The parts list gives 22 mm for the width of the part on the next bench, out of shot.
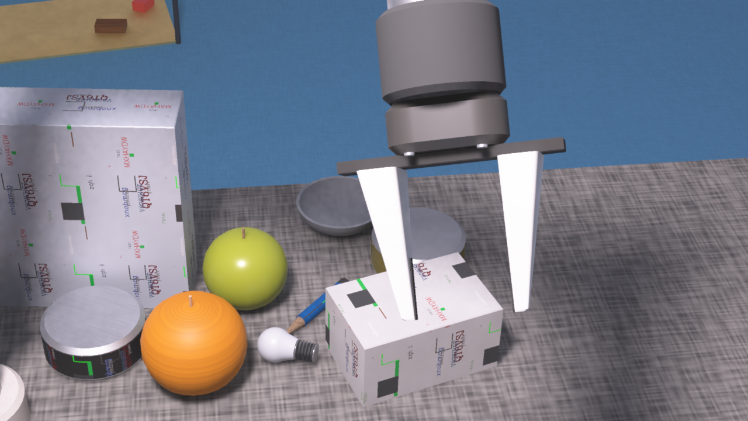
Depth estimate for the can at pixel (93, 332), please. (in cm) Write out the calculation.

Real size ≈ 8.1 cm
Endpoints: (40, 332), (141, 332)
Apparent size = 141 − 40 = 101 px
Focal length ≈ 1220 px
Distance = focal length × real size ÷ apparent size = 1220 × 8.1 ÷ 101 = 97.8 cm
